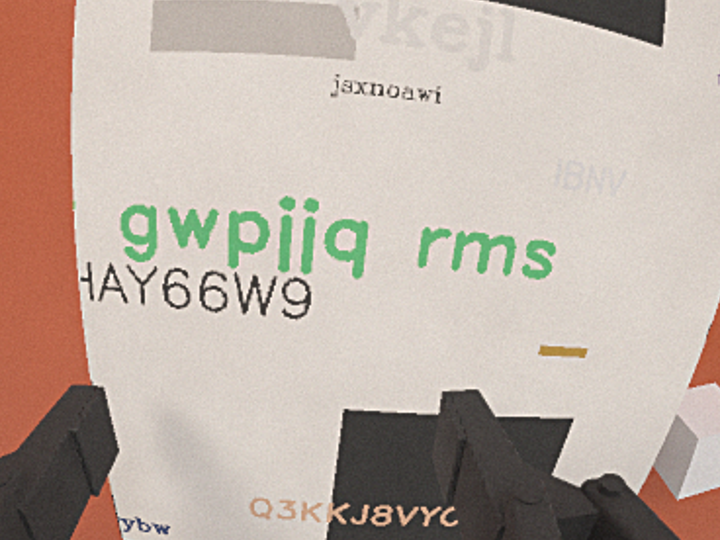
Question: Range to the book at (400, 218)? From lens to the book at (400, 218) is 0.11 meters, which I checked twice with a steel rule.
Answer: 0.11 meters

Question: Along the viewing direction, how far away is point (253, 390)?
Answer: 0.122 meters

